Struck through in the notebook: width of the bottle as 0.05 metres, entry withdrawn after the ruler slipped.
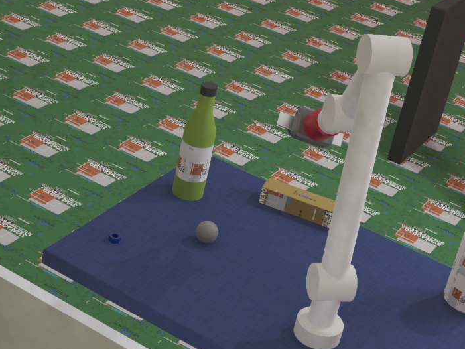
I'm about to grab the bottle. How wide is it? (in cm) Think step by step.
Distance ≈ 204.5 cm
Edges: (182, 137), (213, 143)
Size in the image = √((213 − 182)² + (143 − 137)²) = 32 px
Focal length ≈ 1110 px
Actual size = distance × size in the image / focal length = 204.5 × 32 / 1110 = 5.9 cm
